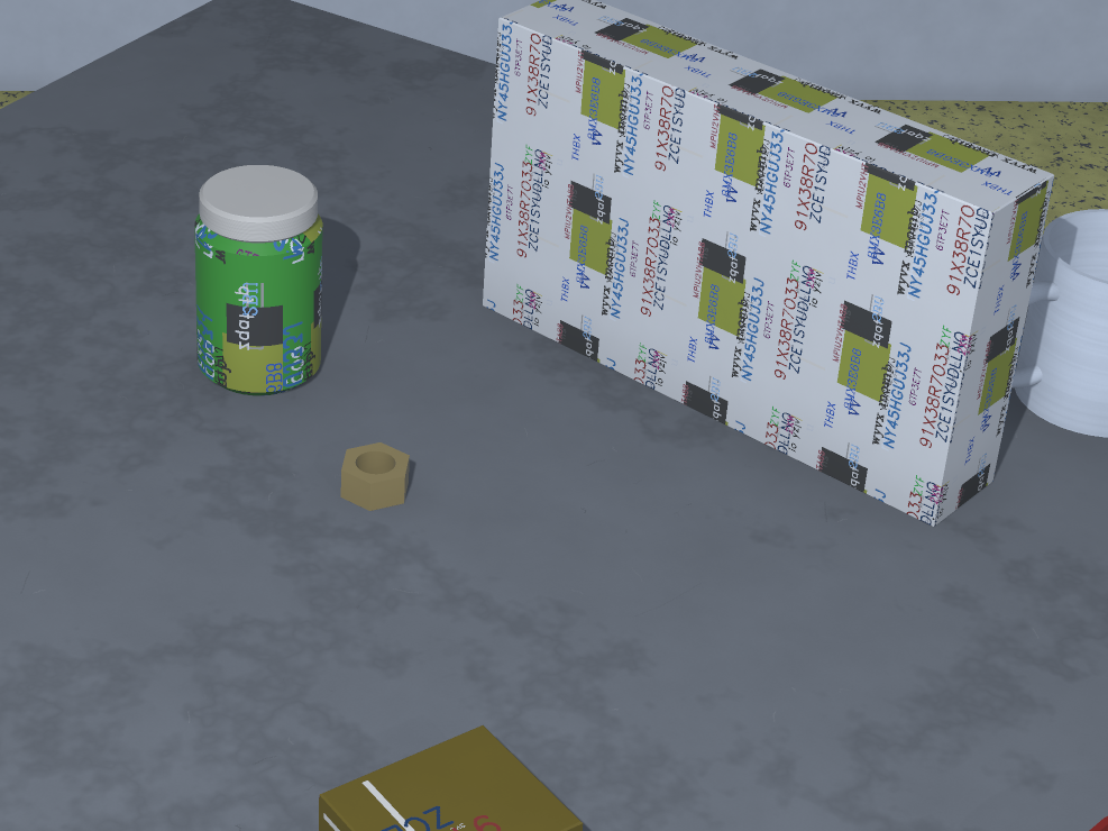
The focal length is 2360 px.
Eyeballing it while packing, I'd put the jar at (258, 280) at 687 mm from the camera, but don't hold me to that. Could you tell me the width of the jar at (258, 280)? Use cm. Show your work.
Depth ≈ 123.5 cm
Edges: (195, 280), (321, 280)
Apparent size = 321 - 195 = 126 px
Physical size = depth · apparent size / focal length = 123.5 · 126 / 2360 = 6.6 cm
